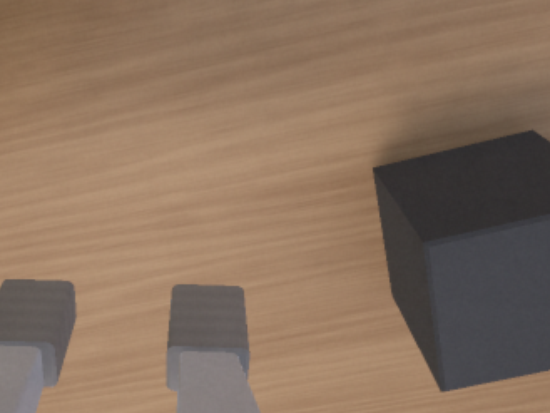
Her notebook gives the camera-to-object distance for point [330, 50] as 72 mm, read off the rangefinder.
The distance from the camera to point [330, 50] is 72 mm.
